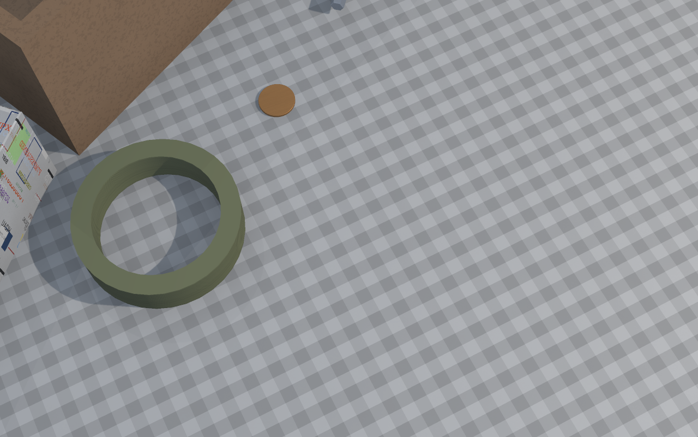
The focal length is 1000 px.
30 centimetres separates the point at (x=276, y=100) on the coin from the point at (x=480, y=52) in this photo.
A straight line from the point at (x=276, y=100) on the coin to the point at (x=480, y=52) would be 30 centimetres long.
